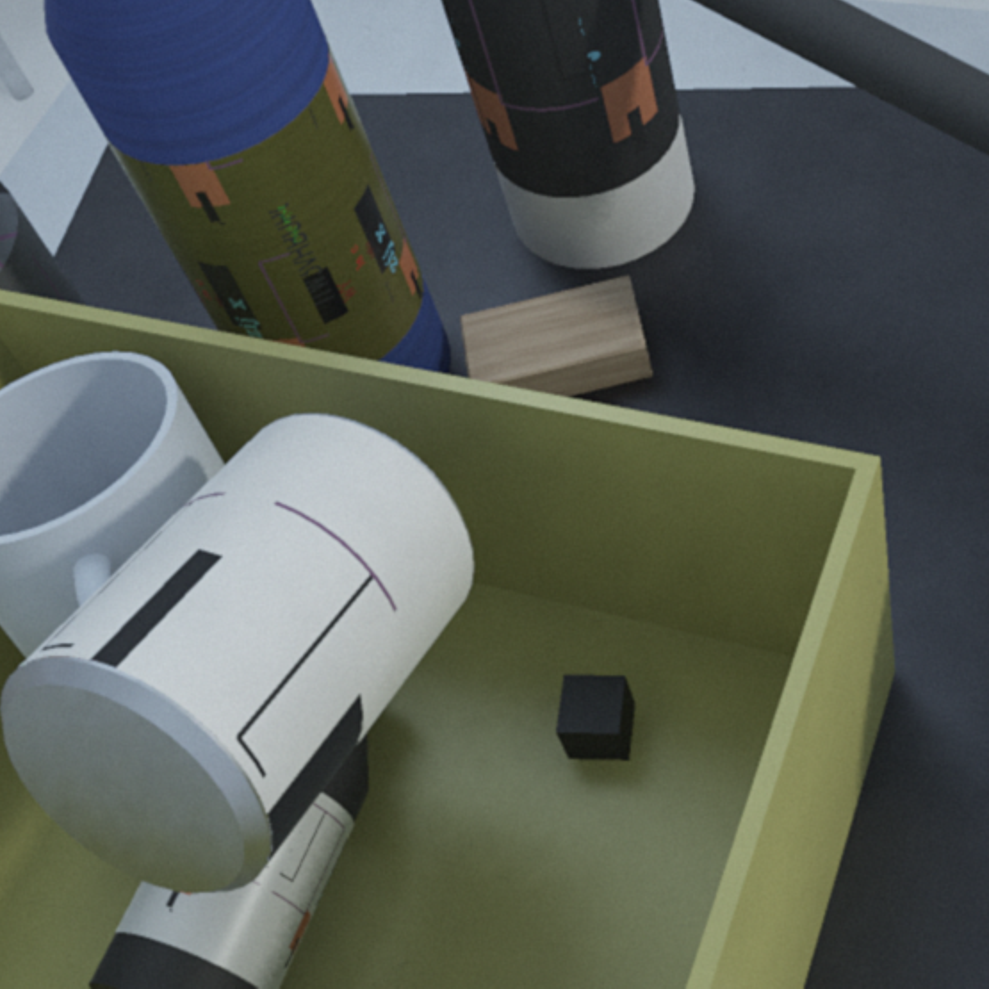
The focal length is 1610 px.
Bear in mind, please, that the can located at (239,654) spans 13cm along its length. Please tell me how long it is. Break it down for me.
Physical size ≈ 13.0 cm, as given
There's nothing to calculate: the length is 13.0 cm.
